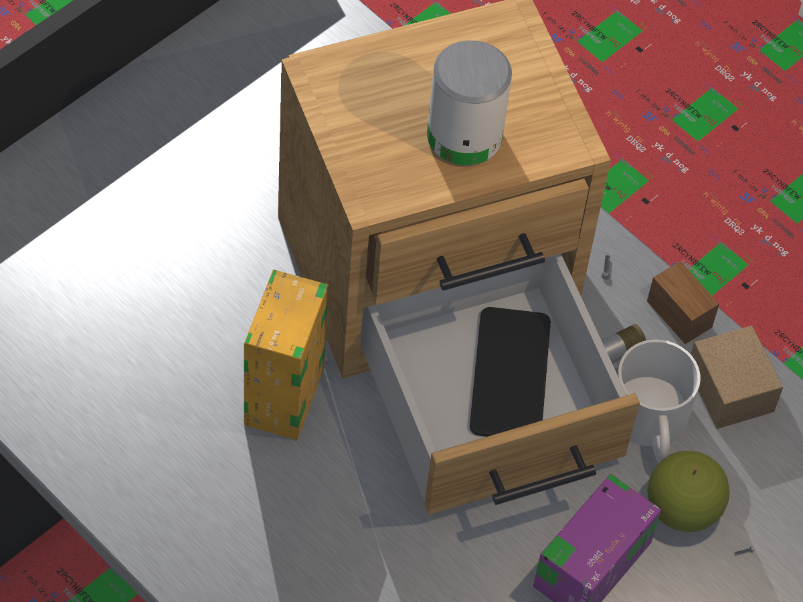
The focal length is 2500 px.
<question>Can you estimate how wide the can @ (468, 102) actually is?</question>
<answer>0.07 m</answer>
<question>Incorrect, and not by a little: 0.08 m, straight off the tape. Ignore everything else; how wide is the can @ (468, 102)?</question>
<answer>0.08 m</answer>
